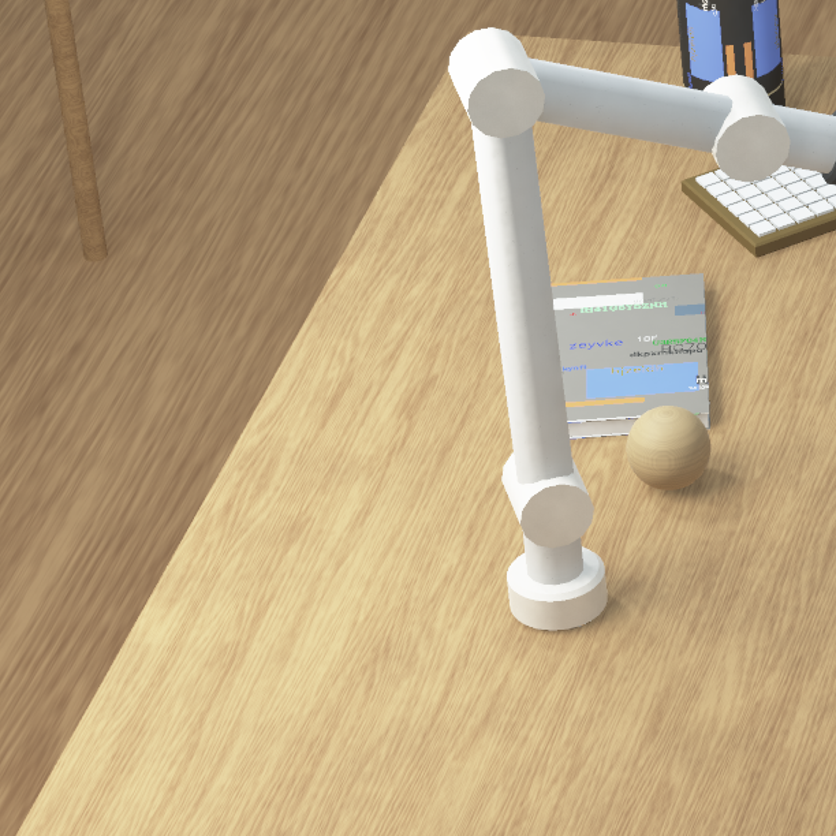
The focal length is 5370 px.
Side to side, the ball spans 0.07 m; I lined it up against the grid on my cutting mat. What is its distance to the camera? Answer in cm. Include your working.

Real span ≈ 7.0 cm (given)
Edges: (627, 439), (709, 456)
Span in the image = sqrt((709 - 627)^2 + (456 - 439)^2) = 84 px
Distance from the camera = focal length * real span / span in the image = 5370 * 7.0 / 84 = 447.5 cm
